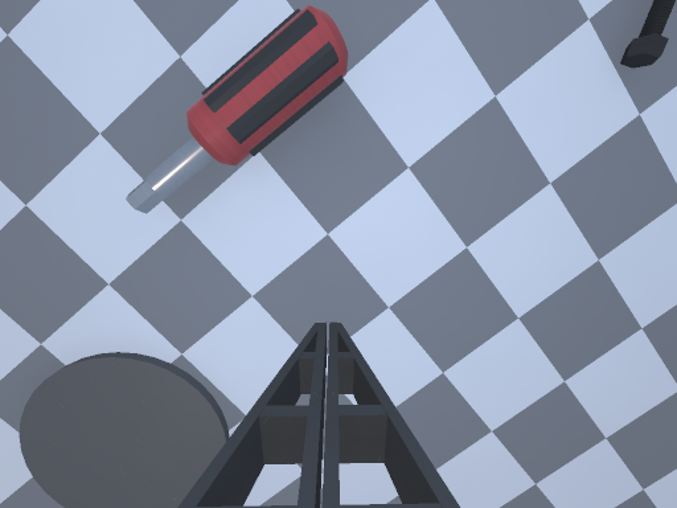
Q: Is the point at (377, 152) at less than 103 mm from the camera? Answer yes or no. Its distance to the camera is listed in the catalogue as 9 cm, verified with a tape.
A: yes
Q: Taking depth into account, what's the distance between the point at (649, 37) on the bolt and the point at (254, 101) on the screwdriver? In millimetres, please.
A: 113 mm
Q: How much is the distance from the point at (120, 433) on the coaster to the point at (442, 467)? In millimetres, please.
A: 126 mm
